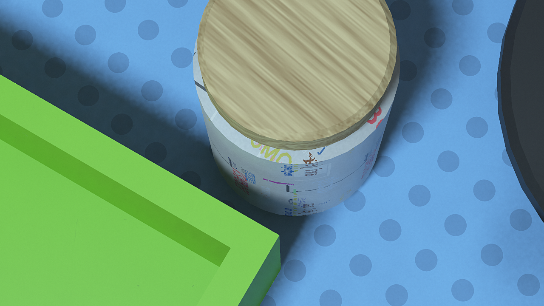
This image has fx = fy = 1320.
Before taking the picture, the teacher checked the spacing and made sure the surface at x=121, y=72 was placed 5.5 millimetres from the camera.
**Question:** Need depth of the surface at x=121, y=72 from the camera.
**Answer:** Roughly 477 millimetres. The 5.5 millimetres figure must have the wrong number or unit.

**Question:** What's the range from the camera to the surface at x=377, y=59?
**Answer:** The depth is 361 millimetres.

